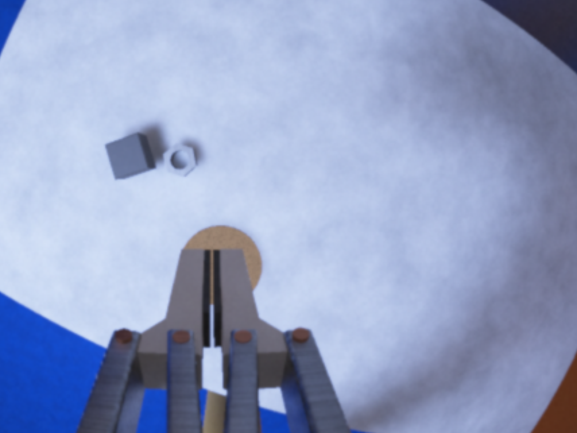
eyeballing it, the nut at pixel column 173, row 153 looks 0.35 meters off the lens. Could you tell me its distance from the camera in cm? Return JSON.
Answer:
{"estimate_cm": 37.5}
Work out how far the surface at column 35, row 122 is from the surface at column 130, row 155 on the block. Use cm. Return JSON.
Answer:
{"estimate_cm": 14.8}
